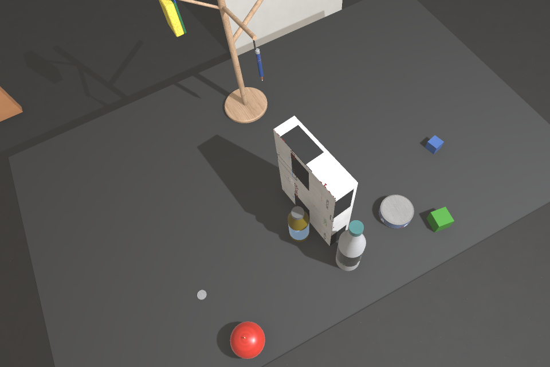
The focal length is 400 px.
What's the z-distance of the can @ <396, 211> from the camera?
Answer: 102.7 cm
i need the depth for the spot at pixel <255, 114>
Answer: 122.9 cm
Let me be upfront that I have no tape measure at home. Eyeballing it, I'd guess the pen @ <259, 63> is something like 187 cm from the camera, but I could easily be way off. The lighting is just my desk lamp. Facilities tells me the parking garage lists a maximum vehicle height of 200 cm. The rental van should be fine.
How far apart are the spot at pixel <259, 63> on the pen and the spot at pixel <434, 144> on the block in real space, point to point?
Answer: 54.5 cm
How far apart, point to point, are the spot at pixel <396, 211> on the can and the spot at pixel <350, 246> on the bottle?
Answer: 23 cm
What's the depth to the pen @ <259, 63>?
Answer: 90.7 cm
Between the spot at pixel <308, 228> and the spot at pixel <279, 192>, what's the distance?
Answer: 15.8 cm
